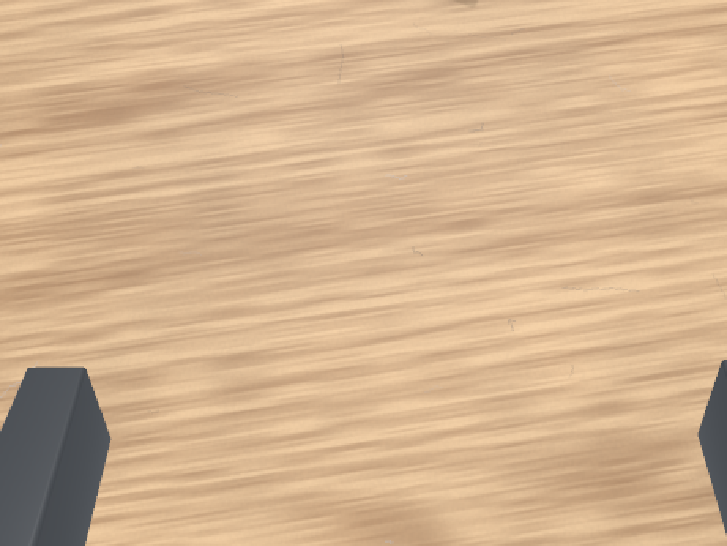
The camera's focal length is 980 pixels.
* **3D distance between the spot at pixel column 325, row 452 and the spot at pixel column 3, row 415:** 7.1 cm.
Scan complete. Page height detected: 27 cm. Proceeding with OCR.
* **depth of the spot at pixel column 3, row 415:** 21.6 cm.
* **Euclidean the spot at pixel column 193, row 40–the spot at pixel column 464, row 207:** 8 cm.
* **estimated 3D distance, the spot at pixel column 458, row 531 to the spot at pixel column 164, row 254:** 9.1 cm.
